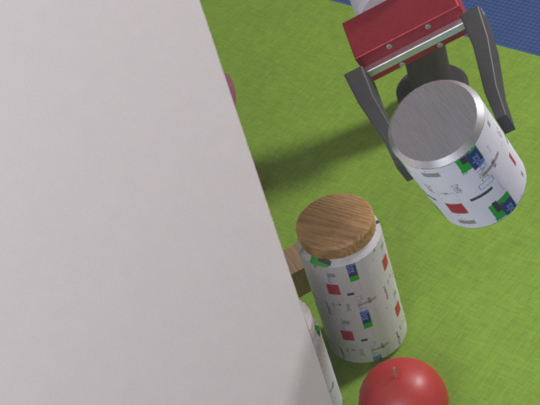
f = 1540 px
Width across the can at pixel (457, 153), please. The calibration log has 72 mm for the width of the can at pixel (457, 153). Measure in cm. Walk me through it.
Actual span = 7.2 cm (from the question)
No estimate is needed, so the answer is 7.2 cm.
